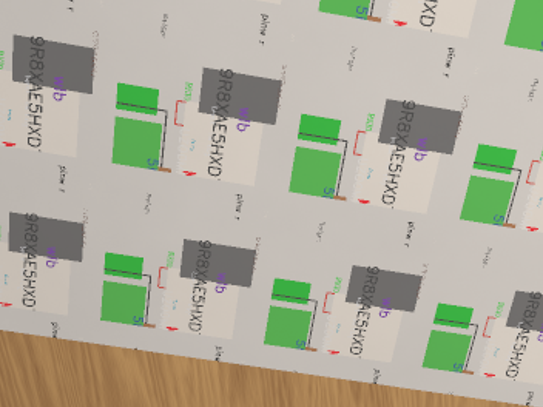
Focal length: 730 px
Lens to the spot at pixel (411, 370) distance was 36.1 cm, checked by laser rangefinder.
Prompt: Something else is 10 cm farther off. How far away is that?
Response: It works out to 46.1 cm.

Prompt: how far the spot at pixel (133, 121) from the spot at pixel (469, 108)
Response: I get 14.9 cm.

